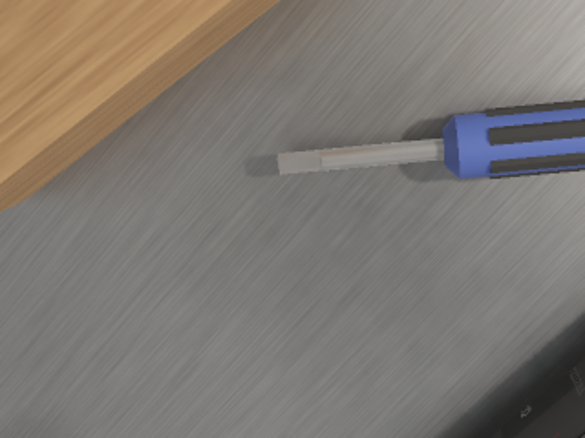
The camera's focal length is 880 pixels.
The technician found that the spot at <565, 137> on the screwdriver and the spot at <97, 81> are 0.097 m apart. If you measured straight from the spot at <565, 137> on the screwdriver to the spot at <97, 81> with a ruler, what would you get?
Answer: 0.097 m
